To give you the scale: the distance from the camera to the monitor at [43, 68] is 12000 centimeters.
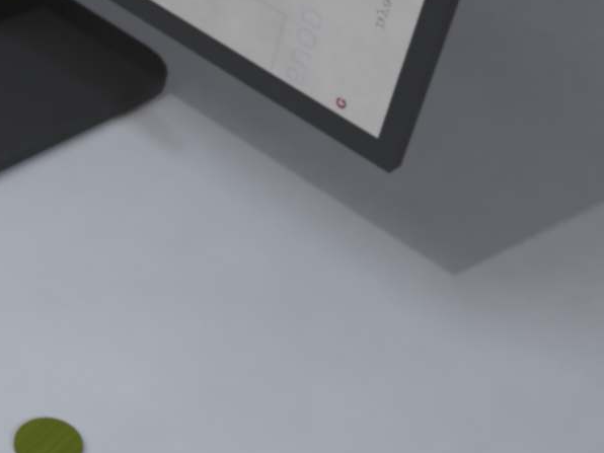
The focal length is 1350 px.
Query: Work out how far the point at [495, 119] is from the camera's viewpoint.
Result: 72.1 centimeters
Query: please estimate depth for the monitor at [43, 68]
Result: That 12000 centimeters doesn't fit this picture. I'd estimate 64 centimeters.
